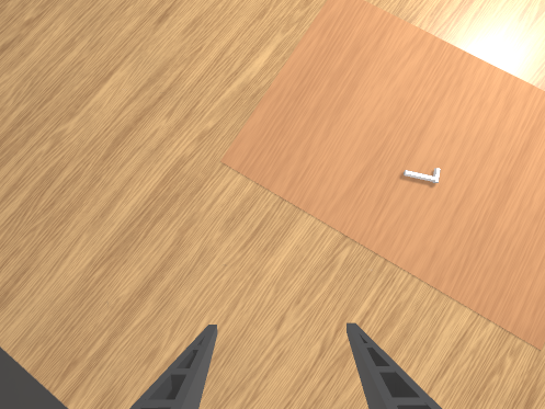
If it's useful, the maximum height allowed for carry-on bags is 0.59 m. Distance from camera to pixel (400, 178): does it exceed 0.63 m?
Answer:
No.
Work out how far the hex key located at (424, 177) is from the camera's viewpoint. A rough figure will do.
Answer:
0.39 m, roughly.
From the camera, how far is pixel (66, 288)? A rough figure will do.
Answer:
It's 0.38 m away.
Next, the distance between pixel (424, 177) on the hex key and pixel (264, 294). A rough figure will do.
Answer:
Roughly 0.23 m.
